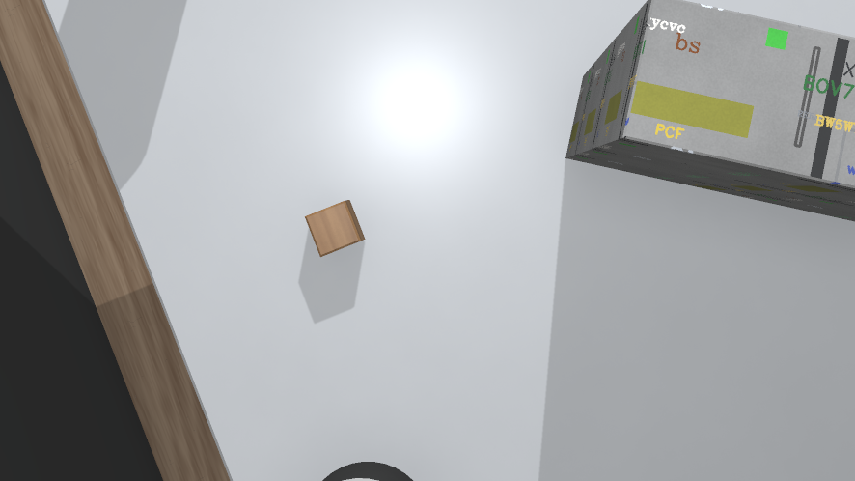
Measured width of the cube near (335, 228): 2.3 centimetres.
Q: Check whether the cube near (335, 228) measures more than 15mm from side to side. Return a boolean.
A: True
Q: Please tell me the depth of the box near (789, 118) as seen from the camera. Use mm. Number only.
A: 346
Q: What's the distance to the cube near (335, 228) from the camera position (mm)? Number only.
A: 586
